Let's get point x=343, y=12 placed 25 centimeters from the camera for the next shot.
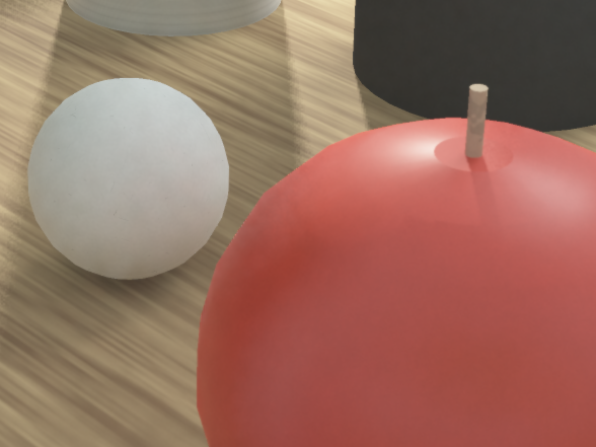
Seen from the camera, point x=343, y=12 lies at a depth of 49 centimeters.
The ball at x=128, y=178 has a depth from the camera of 34 centimeters.
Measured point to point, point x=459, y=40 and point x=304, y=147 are 4 centimeters apart.
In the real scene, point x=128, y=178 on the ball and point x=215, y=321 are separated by 8 centimeters, point to point.
